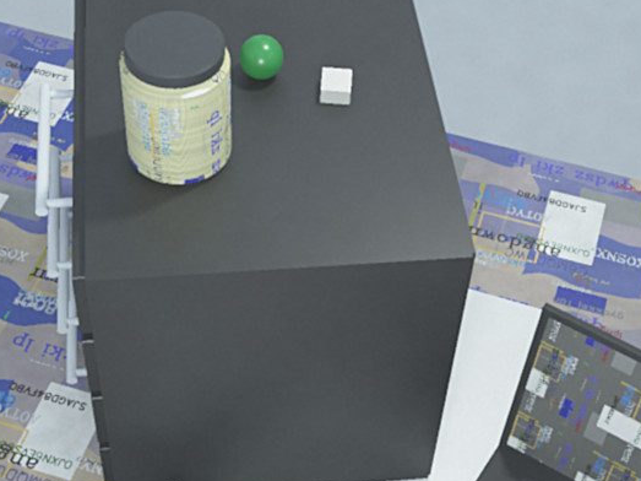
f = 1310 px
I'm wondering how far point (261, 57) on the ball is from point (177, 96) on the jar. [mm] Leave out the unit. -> 162
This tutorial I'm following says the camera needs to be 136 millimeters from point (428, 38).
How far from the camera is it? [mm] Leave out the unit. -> 3002
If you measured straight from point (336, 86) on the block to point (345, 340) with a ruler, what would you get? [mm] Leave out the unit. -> 229
